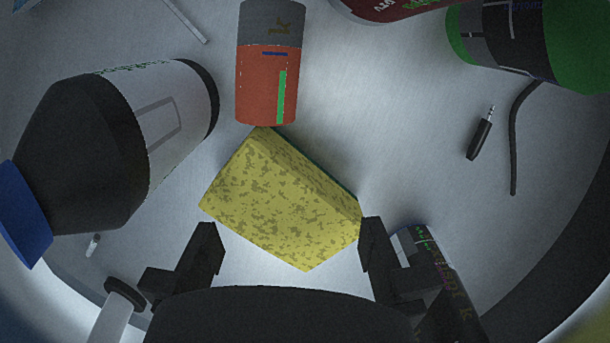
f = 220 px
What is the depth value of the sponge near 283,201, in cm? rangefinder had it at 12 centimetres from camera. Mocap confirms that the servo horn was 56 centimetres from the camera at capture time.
The depth of the sponge near 283,201 is 12 centimetres.

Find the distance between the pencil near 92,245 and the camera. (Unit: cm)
Relative to the camera, the pencil near 92,245 sits at a depth of 20 centimetres.

